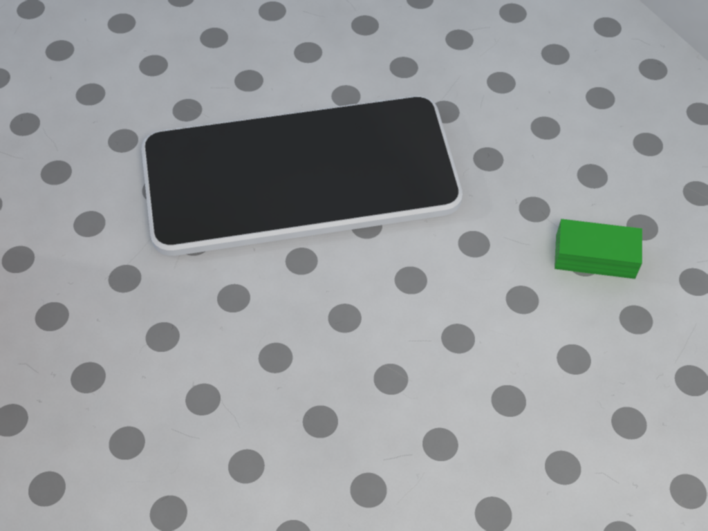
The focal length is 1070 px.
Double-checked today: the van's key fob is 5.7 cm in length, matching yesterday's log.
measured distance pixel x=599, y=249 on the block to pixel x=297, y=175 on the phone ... 15.3 cm.
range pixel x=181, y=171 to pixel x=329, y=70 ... 10.7 cm.
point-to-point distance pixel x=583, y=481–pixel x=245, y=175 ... 22.1 cm.
